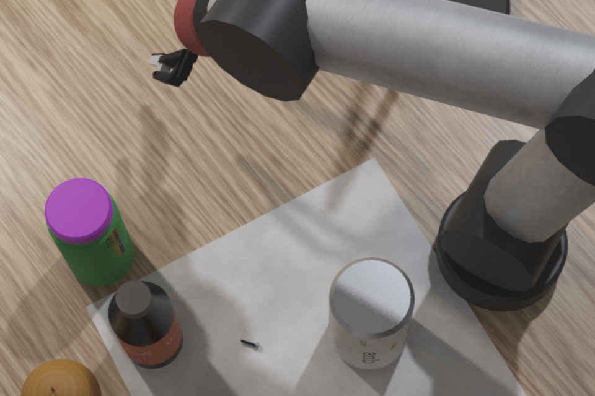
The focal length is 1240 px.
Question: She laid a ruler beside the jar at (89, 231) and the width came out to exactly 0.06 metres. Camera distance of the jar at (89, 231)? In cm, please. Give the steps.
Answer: Physical size = 6.0 cm (as stated)
Endpoints: (57, 246), (122, 217)
Apparent size = sqrt((122 - 57)^2 + (246 - 217)^2) = 71 px
Depth = focal length * physical size / apparent size = 1240 * 6.0 / 71 = 104.8 cm
